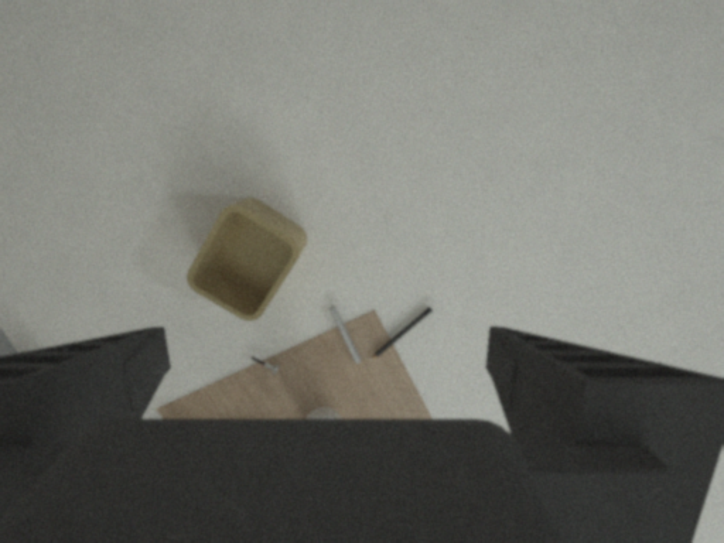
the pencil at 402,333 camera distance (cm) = 48.4
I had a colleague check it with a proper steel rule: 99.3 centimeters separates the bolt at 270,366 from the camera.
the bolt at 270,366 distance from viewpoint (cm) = 99.3
